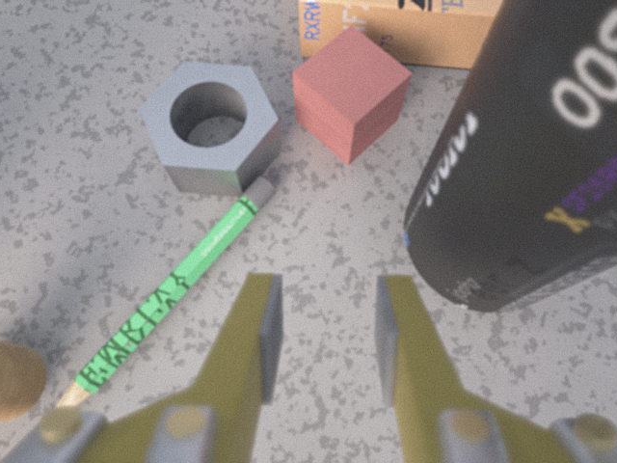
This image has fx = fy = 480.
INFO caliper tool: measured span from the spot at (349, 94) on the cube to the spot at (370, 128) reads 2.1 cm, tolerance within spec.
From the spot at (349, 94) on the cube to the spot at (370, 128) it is 2.1 cm.
